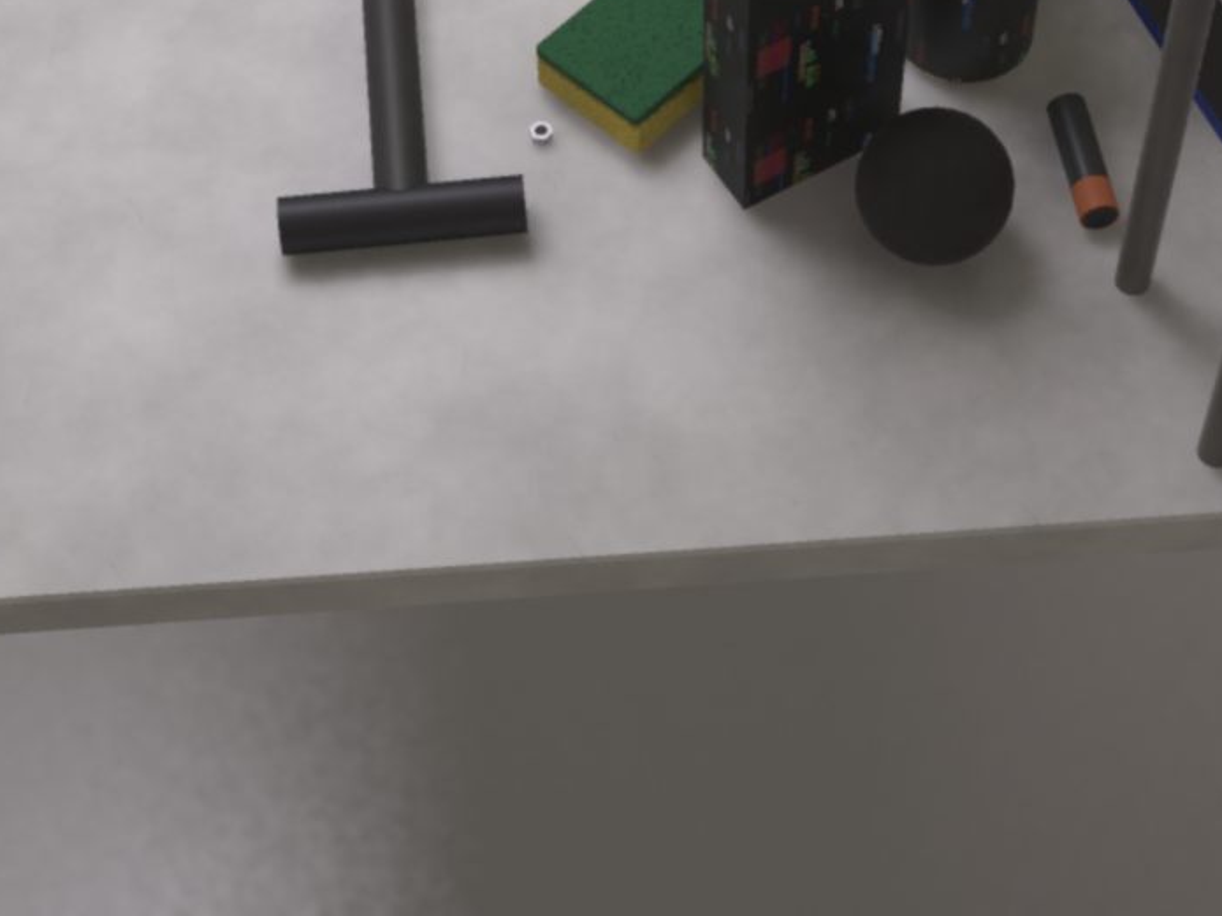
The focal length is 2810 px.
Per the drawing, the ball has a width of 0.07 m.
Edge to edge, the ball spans 0.07 m.
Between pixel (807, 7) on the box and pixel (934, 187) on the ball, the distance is 0.1 m.
